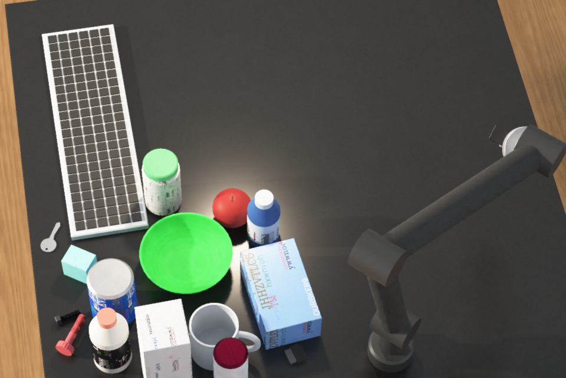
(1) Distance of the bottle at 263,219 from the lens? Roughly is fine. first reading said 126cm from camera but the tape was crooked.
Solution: 254cm or so.
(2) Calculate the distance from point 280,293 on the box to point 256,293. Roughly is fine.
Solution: It's about 4cm.
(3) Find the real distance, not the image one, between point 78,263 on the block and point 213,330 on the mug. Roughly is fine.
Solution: Close to 25cm.
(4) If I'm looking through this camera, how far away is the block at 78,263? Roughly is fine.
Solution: Its depth is about 254cm.
